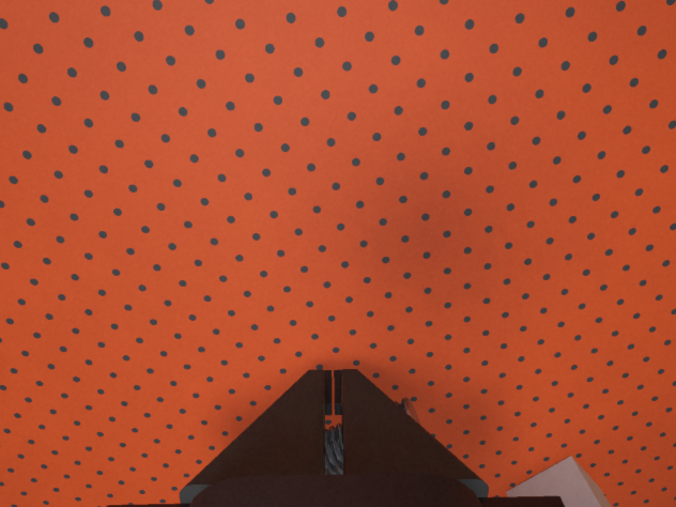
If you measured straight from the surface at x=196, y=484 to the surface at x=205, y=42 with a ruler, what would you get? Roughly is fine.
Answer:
I'd say 10 cm.
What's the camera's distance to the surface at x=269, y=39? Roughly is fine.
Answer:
Maybe 12 cm.
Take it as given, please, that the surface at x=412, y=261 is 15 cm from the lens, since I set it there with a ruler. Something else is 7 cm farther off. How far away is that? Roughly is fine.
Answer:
That comes to 22 cm.
